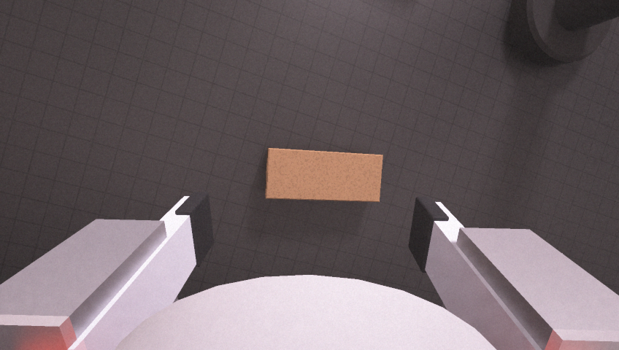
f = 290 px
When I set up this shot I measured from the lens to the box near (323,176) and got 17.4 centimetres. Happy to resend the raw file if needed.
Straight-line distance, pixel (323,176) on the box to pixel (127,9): 14.6 centimetres.
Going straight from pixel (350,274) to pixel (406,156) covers 9.1 centimetres.
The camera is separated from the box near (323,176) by 17.4 centimetres.
